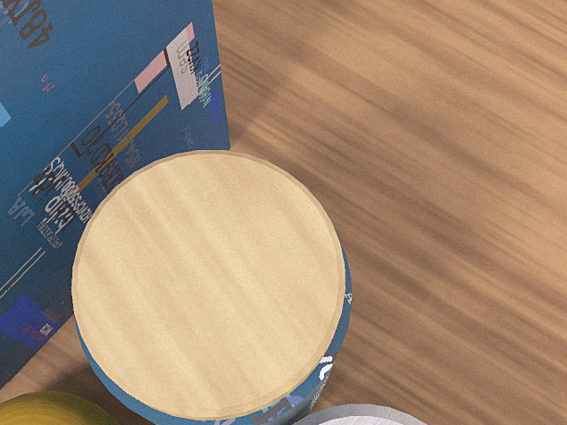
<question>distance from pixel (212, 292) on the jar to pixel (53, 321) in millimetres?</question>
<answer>Roughly 156 millimetres in a straight line.</answer>
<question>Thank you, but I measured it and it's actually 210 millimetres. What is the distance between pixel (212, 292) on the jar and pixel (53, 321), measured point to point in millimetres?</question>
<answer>It comes to 210 millimetres.</answer>
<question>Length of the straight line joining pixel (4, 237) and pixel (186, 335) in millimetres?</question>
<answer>Straight line: 105 millimetres.</answer>
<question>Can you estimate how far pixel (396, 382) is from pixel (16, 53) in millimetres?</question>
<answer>311 millimetres</answer>
